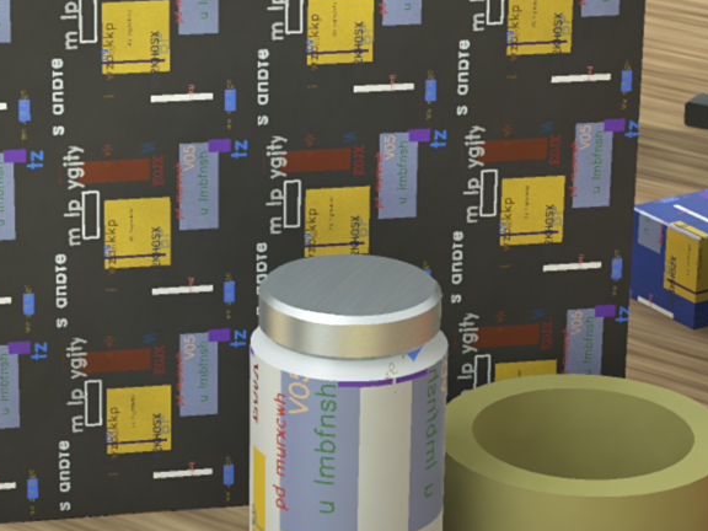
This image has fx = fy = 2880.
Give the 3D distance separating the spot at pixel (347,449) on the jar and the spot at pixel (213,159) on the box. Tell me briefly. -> 133 mm or so.
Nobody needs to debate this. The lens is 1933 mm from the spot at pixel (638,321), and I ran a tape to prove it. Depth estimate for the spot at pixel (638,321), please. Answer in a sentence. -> It's 1933 mm away.
